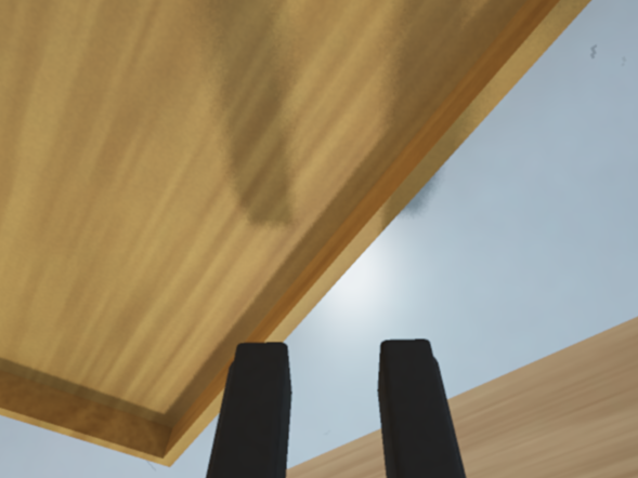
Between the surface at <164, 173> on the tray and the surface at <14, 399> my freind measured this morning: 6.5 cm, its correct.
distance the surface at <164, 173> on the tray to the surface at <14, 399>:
6.5 cm
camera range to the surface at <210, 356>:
10.1 cm
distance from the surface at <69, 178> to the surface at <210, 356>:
4.4 cm
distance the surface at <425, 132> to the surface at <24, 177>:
6.1 cm
